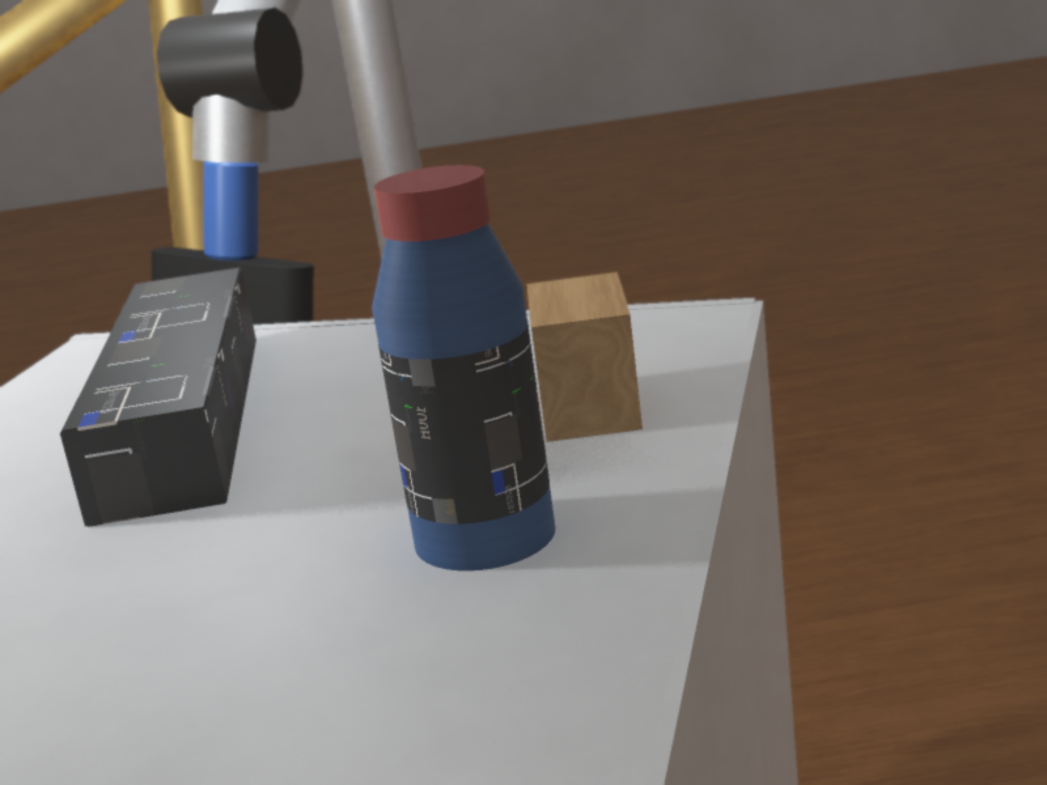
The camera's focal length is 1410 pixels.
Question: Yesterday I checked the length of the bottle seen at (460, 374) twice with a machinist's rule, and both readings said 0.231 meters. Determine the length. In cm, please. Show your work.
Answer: Actual size = 23.1 cm, as given
No estimate is needed, so the answer is 23.1 cm.
